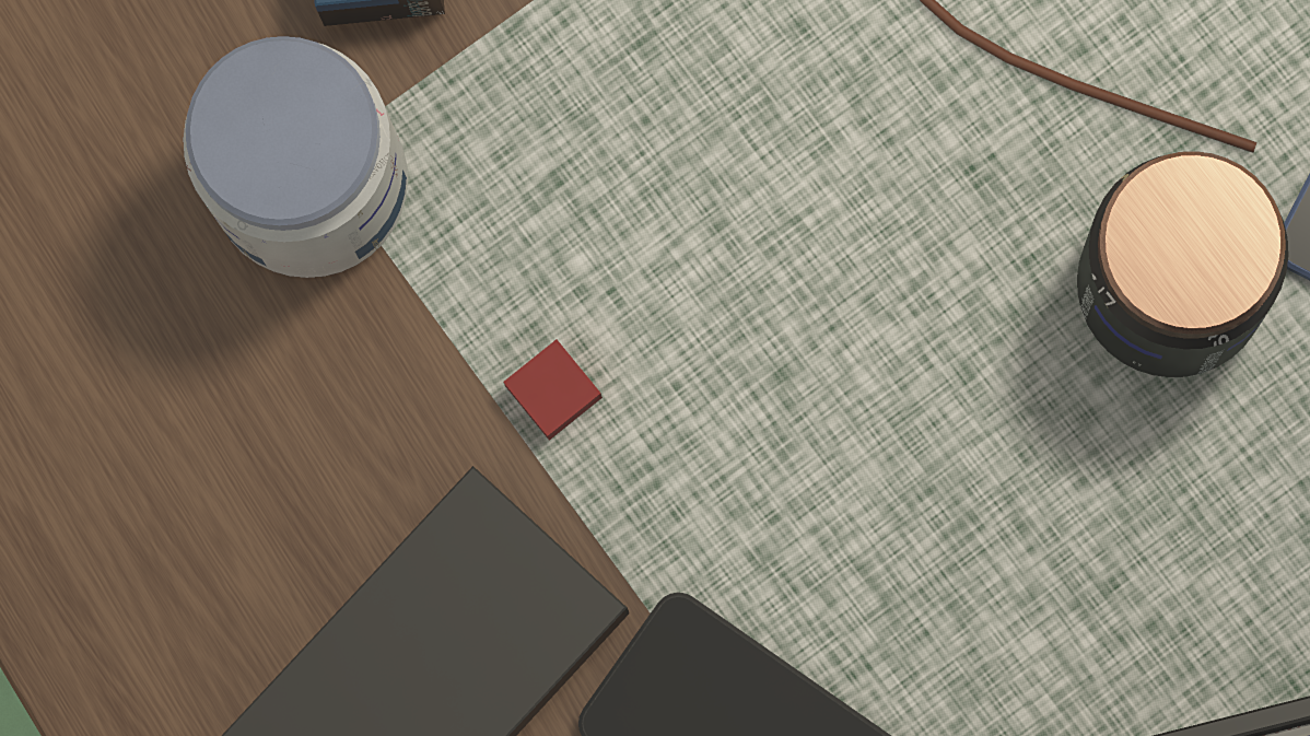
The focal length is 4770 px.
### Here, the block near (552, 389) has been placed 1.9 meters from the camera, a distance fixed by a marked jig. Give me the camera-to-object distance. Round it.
1.9 meters.

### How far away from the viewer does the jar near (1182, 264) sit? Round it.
1.8 meters.

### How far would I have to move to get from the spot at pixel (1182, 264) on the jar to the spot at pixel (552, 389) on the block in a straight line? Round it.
0.3 meters.

